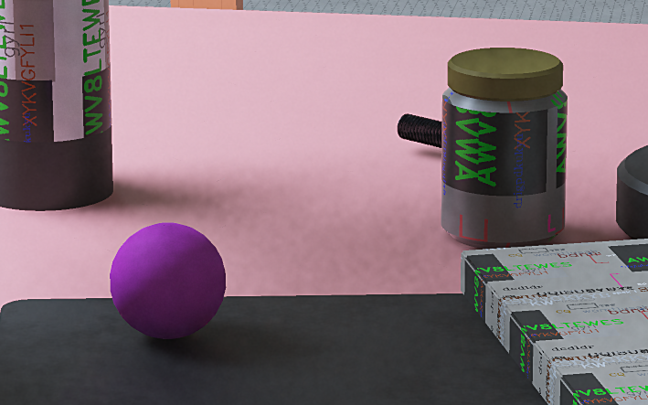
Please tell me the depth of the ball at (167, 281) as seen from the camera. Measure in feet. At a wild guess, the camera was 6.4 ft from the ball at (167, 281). About 4.7 ft
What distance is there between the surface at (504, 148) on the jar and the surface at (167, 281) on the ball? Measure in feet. About 0.8 ft
